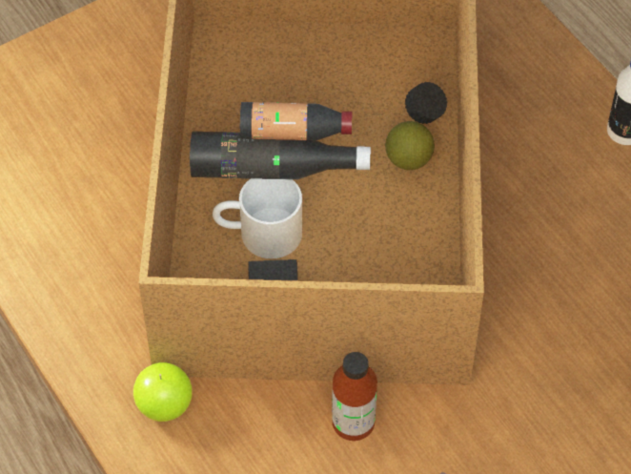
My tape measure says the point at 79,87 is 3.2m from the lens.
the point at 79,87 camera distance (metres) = 3.2
